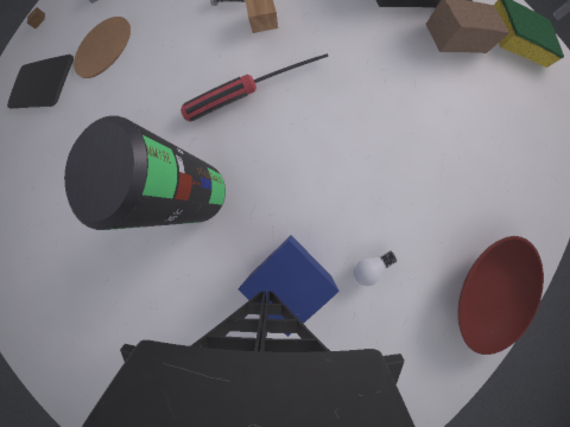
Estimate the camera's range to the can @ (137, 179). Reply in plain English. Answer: Roughly 9.9cm from the viewpoint.
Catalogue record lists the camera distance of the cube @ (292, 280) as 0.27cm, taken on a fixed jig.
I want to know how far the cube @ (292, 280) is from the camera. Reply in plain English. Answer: I think there's been a mix-up: it looks like 17.9cm, not 0.27cm.
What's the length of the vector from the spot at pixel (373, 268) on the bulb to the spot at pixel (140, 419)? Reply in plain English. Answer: About 18.6cm apart.
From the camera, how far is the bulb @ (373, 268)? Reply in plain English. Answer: Roughly 20.3cm from the viewpoint.
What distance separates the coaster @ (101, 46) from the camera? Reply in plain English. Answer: Somewhere near 23.7cm.
